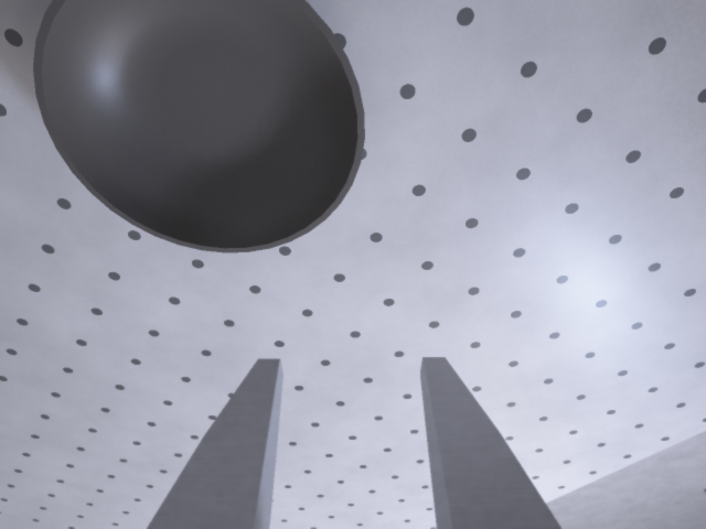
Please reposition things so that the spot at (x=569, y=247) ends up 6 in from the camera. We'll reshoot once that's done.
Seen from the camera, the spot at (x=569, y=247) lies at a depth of 11 in.
